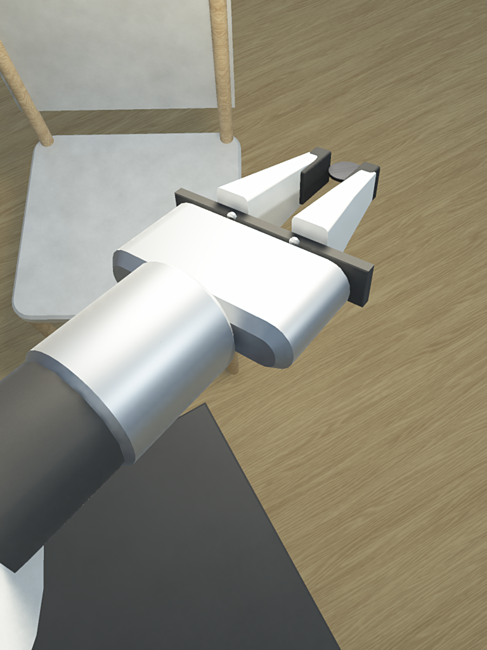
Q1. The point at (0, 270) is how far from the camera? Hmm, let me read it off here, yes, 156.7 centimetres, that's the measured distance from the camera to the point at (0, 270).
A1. 156.7 centimetres.

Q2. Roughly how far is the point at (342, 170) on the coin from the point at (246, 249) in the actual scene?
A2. 9.5 centimetres.

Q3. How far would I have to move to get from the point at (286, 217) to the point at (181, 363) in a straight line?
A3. 12.6 centimetres.

